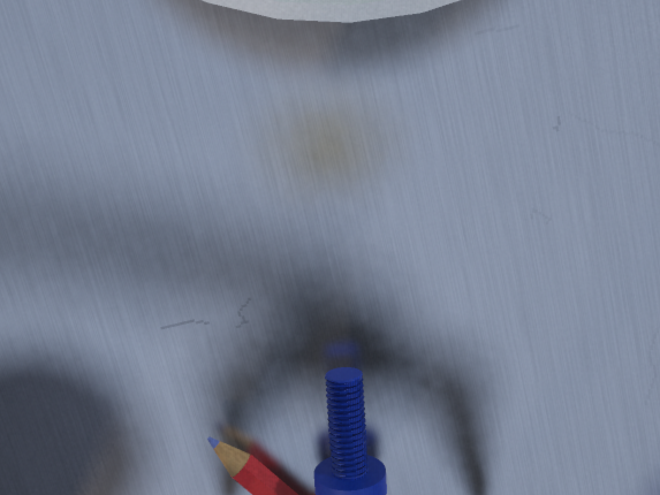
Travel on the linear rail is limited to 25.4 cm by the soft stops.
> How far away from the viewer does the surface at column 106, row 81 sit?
Somewhere near 15.4 cm.
